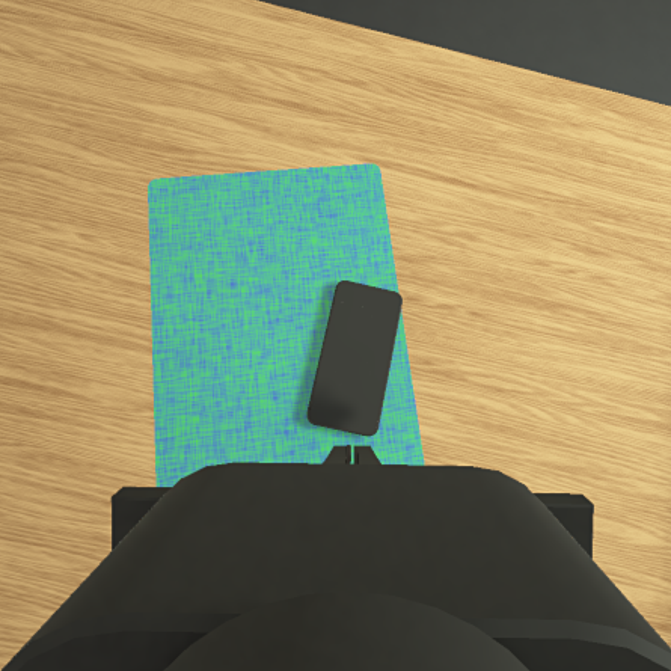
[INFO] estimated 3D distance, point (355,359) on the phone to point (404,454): 11 cm
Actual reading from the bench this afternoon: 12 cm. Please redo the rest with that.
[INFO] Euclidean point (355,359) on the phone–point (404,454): 12 cm
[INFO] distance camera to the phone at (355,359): 48 cm
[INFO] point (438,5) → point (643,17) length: 81 cm
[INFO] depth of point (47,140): 51 cm
